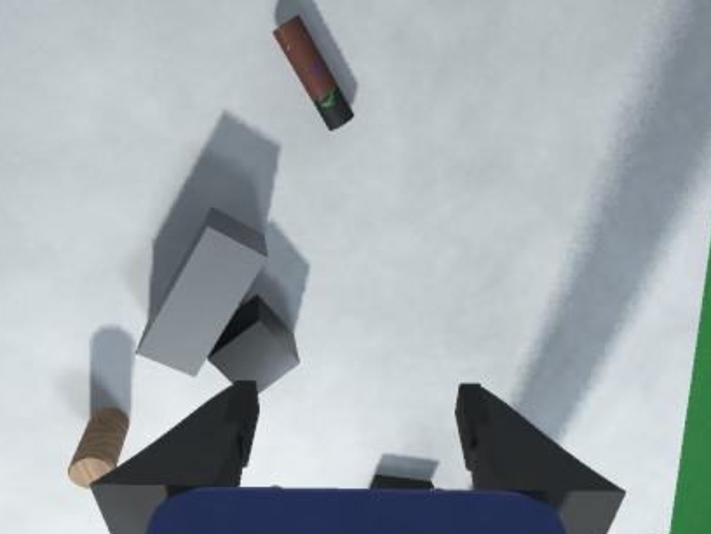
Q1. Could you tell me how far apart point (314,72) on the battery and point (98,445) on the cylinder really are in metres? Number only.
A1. 0.209

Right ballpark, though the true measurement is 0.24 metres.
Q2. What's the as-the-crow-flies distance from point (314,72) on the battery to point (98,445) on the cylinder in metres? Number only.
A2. 0.24

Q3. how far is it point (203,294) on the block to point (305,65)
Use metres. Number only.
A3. 0.13

